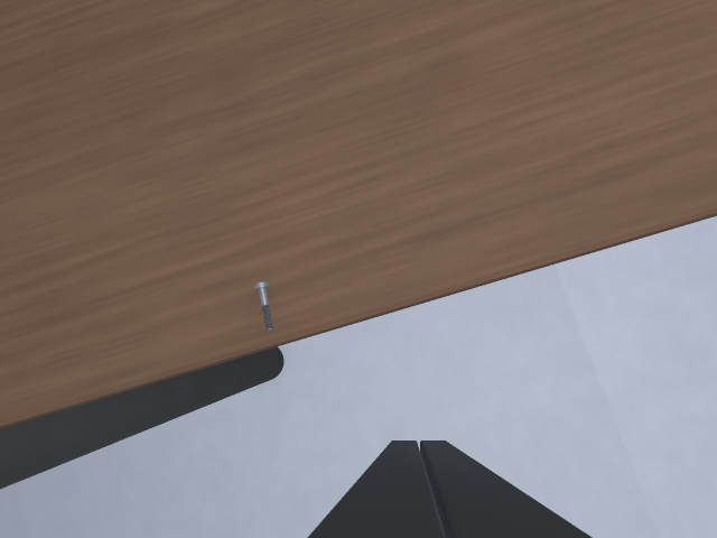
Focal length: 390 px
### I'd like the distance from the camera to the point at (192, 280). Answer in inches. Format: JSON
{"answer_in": 6.4}

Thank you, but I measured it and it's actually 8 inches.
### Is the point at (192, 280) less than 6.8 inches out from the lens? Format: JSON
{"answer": false}

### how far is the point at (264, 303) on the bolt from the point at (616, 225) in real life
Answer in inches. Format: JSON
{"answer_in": 6.7}

